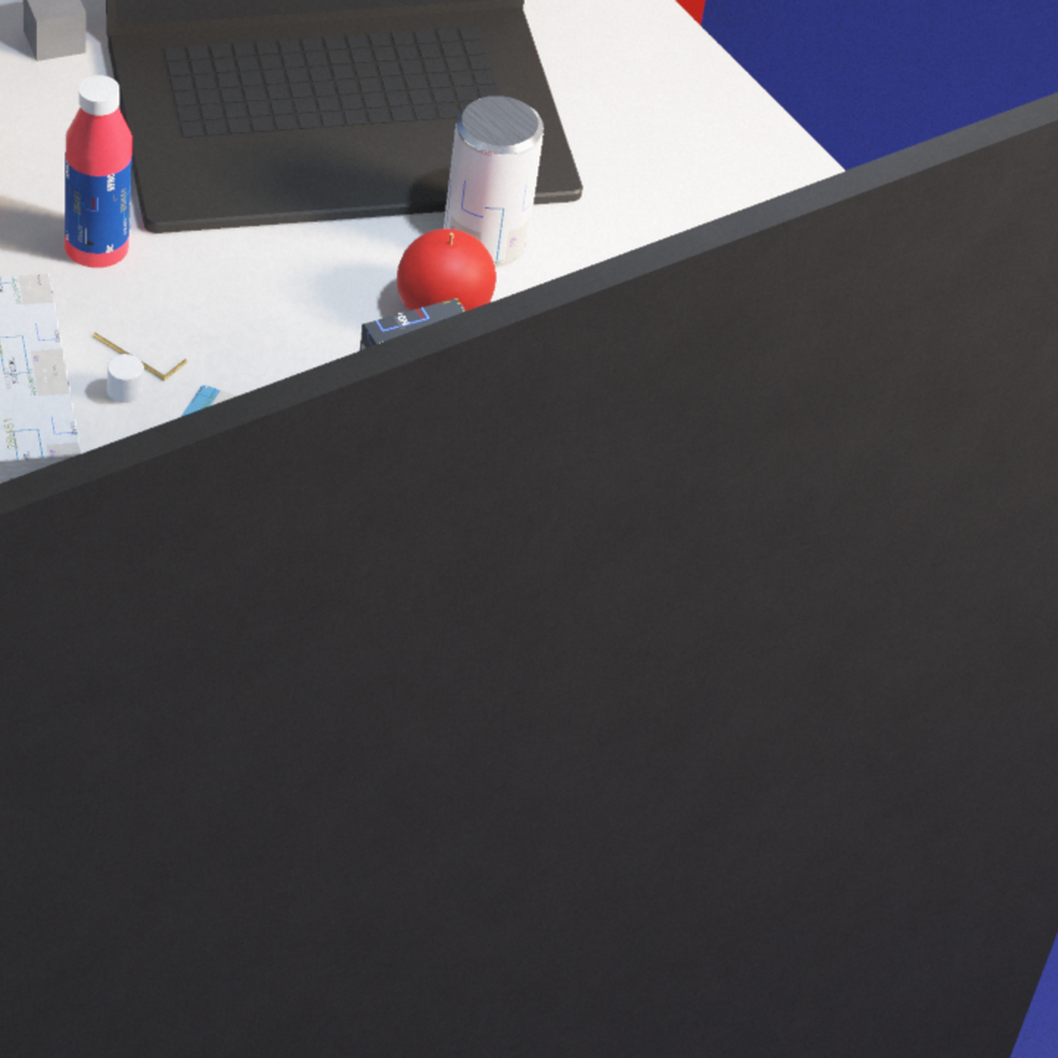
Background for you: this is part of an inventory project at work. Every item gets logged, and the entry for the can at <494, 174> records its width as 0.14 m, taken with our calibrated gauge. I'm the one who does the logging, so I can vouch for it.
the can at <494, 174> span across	0.14 m
